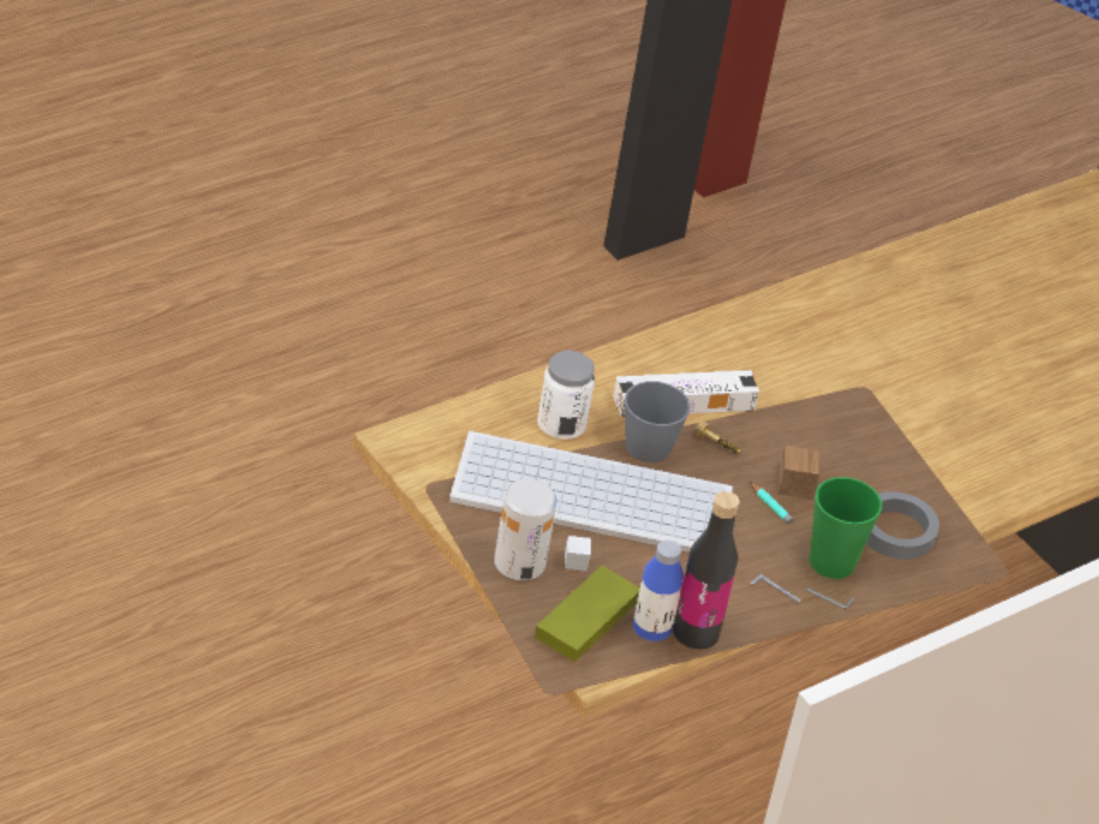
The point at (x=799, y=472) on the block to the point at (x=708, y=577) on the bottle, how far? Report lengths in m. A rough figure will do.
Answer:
0.3 metres.
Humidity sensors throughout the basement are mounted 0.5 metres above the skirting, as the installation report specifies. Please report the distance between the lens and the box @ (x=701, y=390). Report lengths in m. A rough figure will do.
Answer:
3.9 metres.
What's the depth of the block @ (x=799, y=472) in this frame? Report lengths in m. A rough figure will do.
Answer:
3.8 metres.
